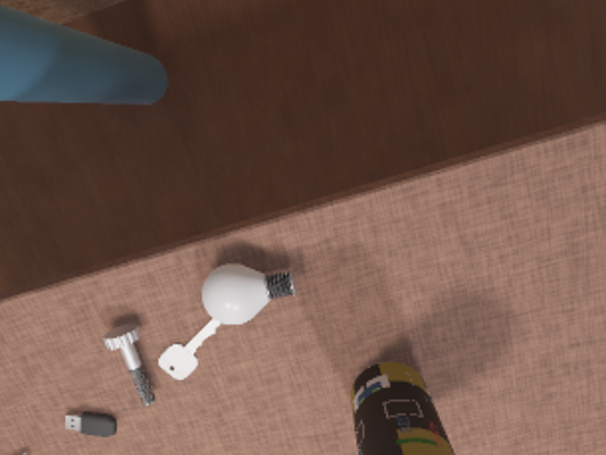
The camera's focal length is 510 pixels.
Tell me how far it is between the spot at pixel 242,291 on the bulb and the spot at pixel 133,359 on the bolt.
Approximately 9.8cm
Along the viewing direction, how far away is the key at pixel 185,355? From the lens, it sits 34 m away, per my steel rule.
It looks closer to 34.4cm, so I'd double-check that 34 m.
